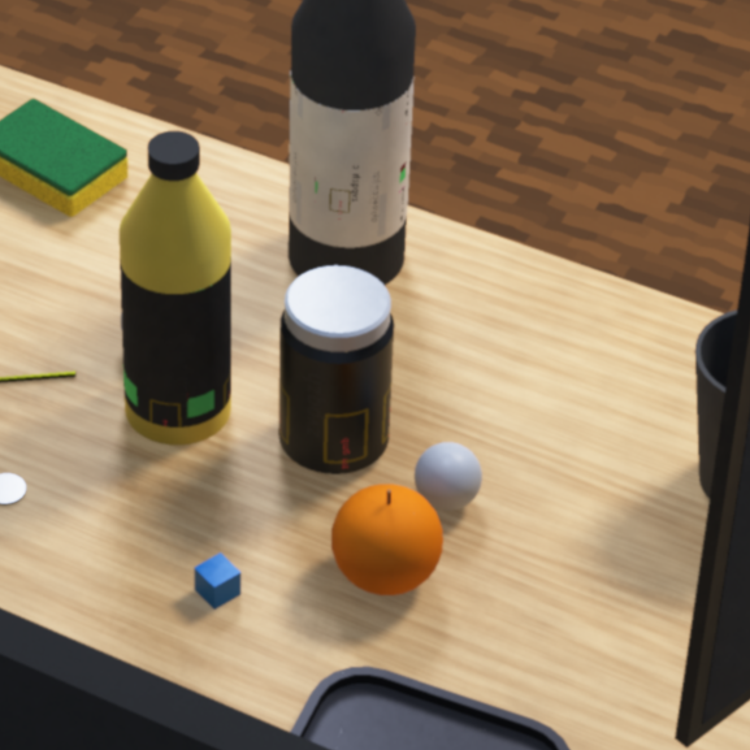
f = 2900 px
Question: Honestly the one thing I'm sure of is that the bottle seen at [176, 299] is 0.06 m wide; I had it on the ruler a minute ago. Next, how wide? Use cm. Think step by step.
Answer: True size ≈ 6.0 cm (given)
No estimate is needed, so the answer is 6.0 cm.
